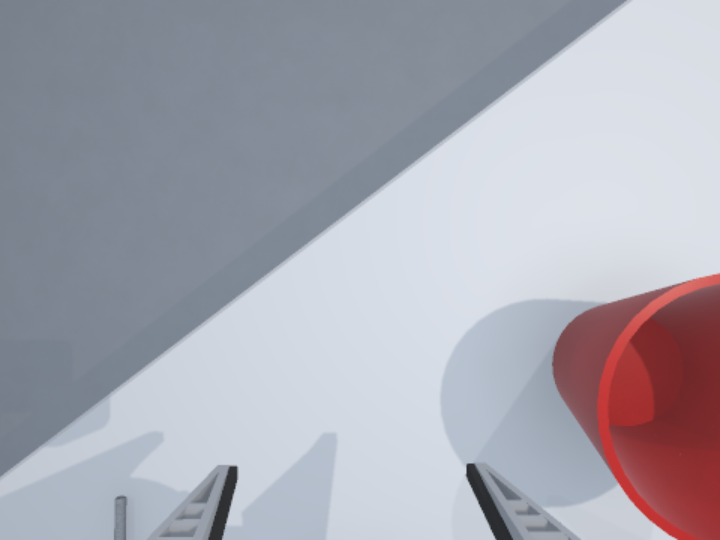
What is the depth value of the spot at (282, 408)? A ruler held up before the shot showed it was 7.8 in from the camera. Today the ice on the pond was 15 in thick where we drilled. 7.8 in.
